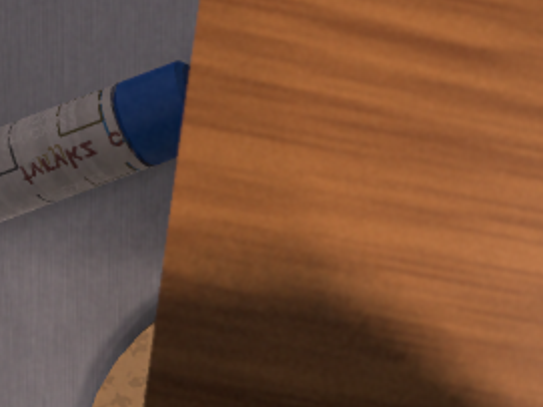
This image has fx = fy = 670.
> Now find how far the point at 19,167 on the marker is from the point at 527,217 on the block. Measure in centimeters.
about 9.2 cm
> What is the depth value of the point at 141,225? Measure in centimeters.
about 13.9 cm
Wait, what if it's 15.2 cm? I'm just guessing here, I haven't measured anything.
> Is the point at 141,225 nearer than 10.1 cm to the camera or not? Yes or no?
no
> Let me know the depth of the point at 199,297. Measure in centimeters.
about 6.7 cm
